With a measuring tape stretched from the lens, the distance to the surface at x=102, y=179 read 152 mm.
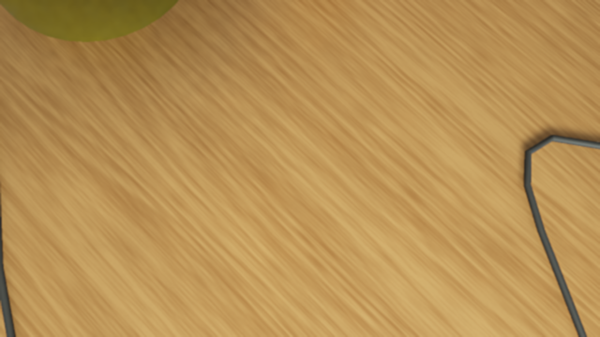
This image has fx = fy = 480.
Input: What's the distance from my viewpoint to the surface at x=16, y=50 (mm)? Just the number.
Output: 162
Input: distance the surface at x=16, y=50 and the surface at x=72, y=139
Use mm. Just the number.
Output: 39
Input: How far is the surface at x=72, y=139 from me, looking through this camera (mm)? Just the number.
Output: 155
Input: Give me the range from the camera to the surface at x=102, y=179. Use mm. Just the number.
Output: 152
